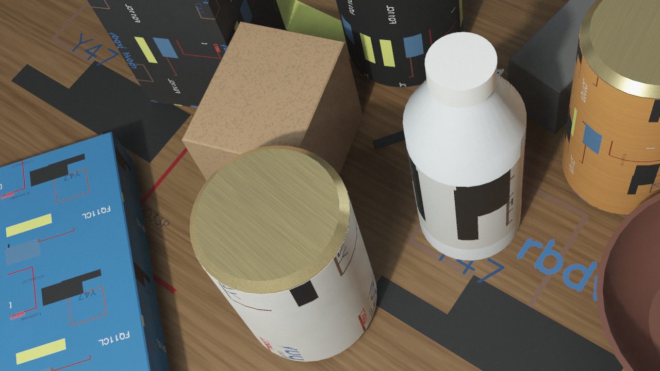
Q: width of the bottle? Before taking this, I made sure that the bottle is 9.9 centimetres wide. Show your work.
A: Real size = 9.9 cm (given)
So the width is 9.9 cm.
